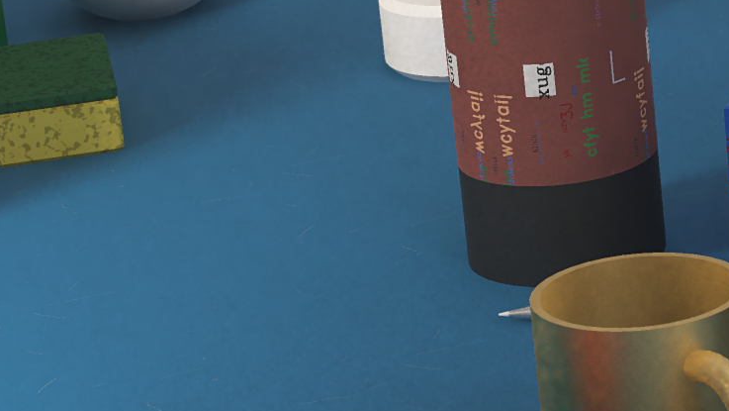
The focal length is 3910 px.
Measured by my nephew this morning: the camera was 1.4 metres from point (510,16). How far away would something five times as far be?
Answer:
That would be 7 metres.
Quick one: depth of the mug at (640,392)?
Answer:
It's 1.18 metres away.
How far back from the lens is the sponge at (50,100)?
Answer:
That's 1.63 metres.
